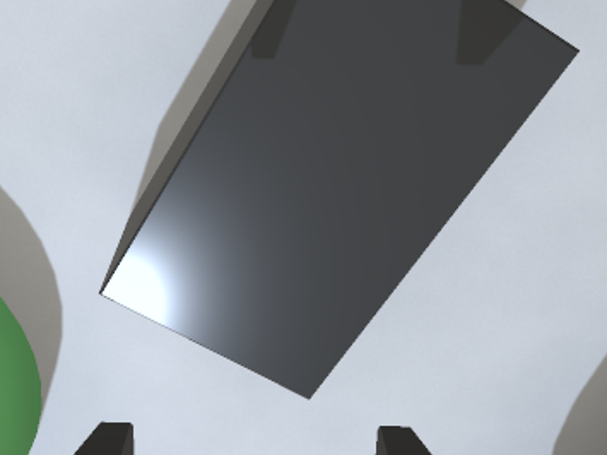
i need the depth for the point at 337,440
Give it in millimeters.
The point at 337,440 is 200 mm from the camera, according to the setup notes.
200 mm
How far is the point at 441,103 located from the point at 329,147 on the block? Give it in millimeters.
19 mm
